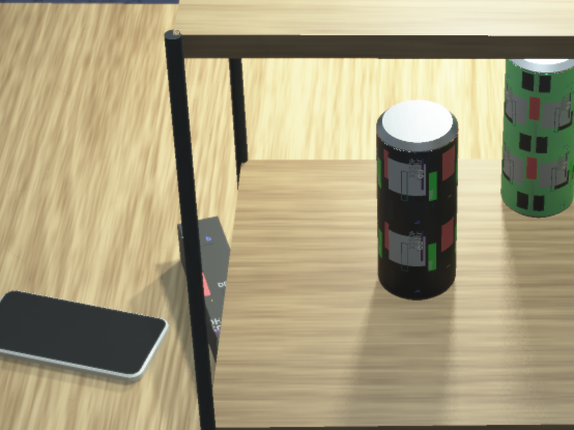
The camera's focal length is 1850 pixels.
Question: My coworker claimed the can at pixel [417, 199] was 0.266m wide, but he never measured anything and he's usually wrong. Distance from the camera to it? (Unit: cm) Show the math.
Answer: Real size ≈ 5.1 cm
Edge pixels: (377, 200), (456, 200)
Apparent size = 456 - 377 = 79 px
Distance = focal length * real size / apparent size = 1850 * 5.1 / 79 = 119.4 cm
